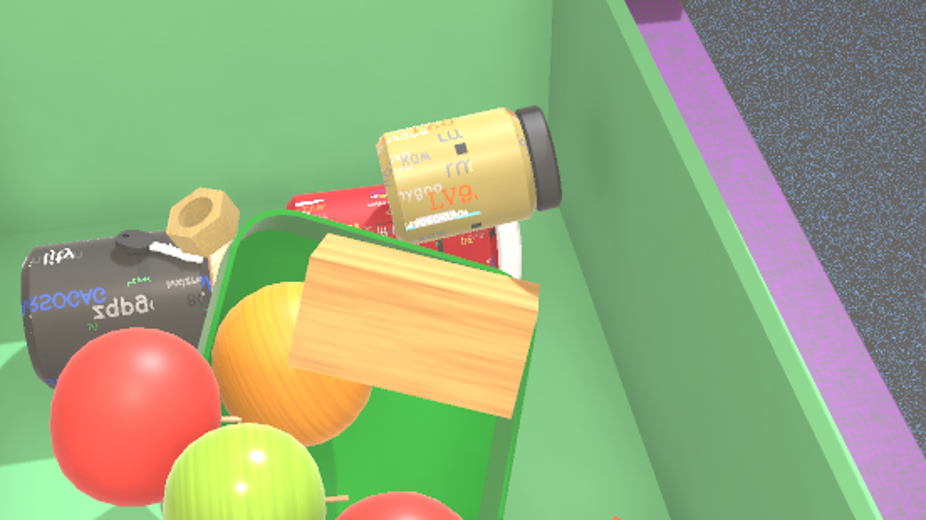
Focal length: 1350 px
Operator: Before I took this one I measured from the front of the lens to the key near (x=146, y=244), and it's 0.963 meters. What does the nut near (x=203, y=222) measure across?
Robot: ~0.044 meters
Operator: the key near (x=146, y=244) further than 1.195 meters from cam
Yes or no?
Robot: no
